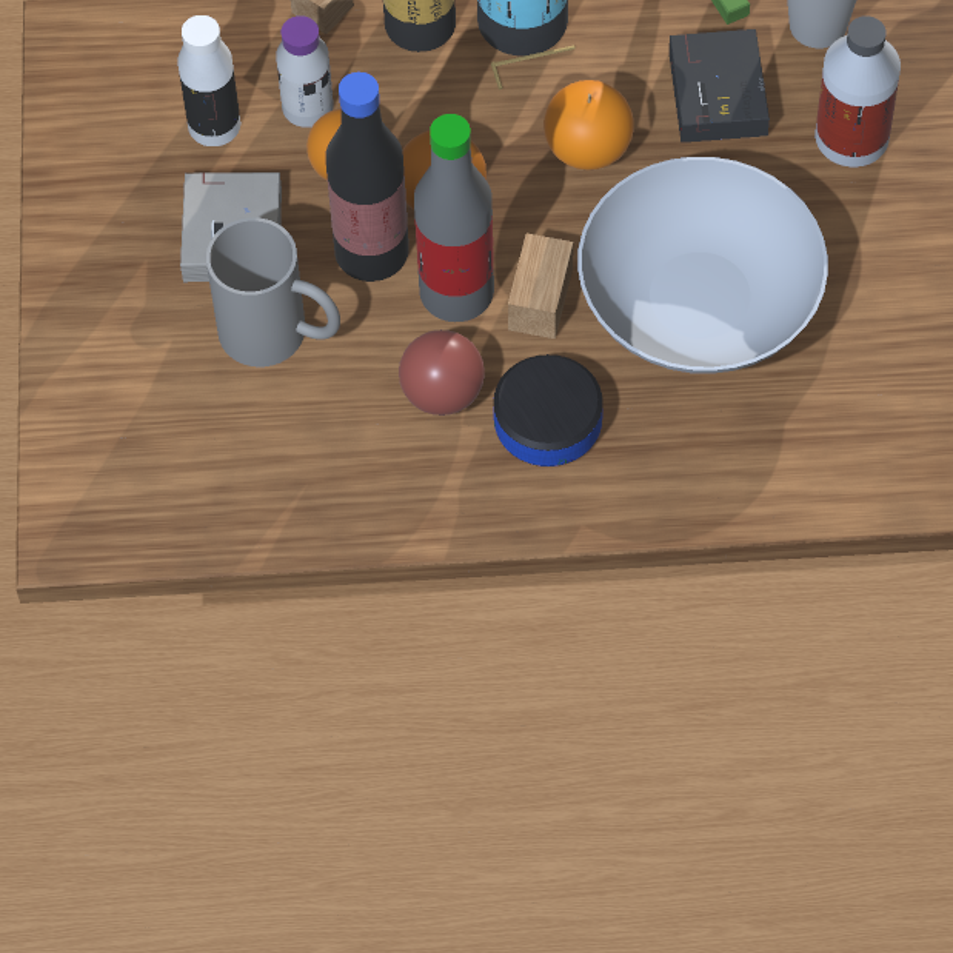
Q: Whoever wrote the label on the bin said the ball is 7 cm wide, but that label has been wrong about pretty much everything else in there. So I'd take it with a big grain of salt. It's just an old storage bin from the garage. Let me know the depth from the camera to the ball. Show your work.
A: Physical span ~ 6.5 cm
Edges: (399, 372), (484, 372)
Span in pixels = 484 - 399 = 85 px
Focal length ~ 3460 px
Depth = focal length * physical span / span in pixels = 3460 * 6.5 / 85 = 264.6 cm
